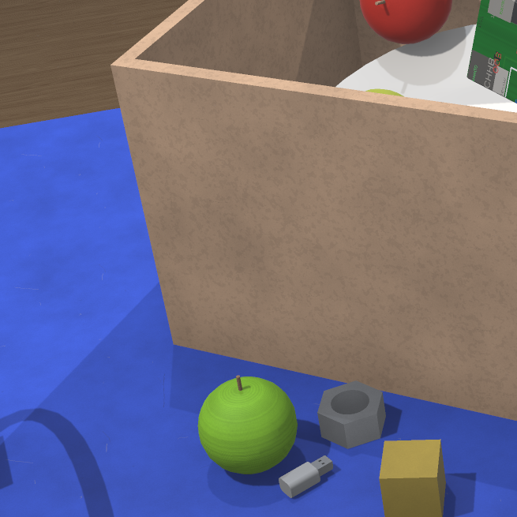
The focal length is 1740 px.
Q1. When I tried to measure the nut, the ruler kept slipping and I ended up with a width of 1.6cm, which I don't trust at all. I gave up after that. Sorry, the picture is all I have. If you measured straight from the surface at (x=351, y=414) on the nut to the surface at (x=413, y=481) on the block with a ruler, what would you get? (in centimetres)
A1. 9.1cm

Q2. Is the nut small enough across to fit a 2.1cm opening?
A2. No

